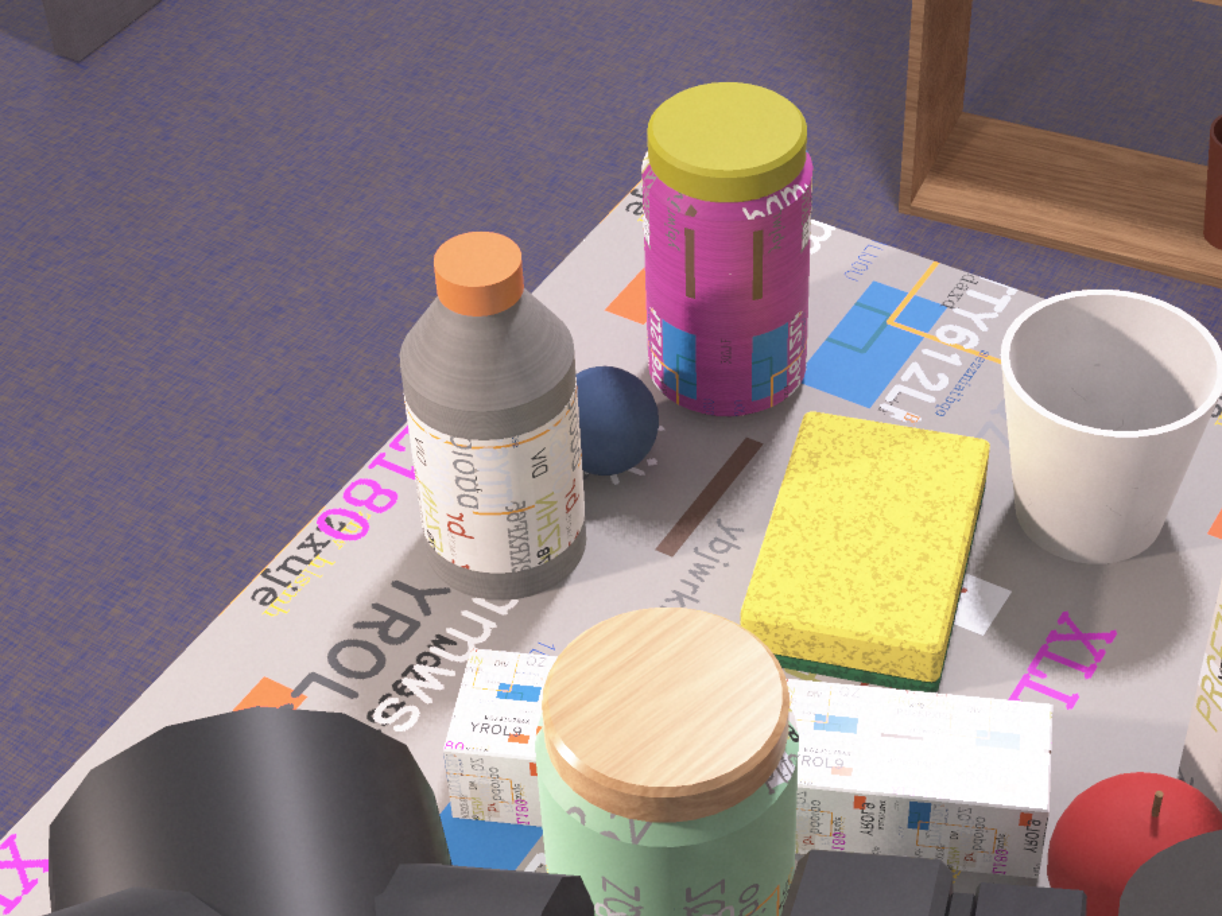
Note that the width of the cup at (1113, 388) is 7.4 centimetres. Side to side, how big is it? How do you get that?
Physical span ≈ 7.4 cm (given)
No estimate is needed, so the answer is 7.4 cm.
